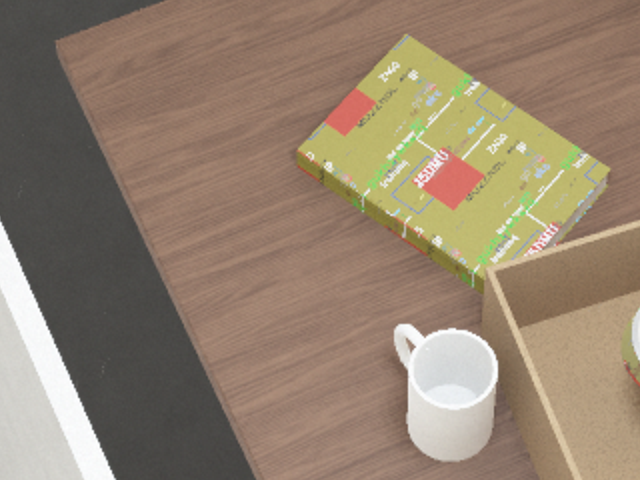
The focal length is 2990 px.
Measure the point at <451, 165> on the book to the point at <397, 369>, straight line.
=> 19 centimetres.
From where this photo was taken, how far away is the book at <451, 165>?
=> 257 centimetres.
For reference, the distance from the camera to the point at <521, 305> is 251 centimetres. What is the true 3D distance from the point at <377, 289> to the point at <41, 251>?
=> 113 centimetres.
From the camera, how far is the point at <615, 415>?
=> 251 centimetres.
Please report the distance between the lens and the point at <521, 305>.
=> 251 centimetres.
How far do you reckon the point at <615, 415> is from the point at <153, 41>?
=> 55 centimetres.
